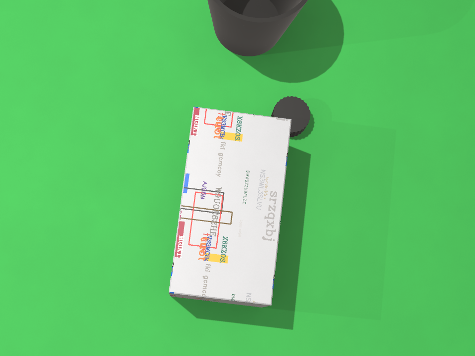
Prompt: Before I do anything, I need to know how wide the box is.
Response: 6.7 cm

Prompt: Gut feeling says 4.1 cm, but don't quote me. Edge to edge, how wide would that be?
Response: 6.7 cm

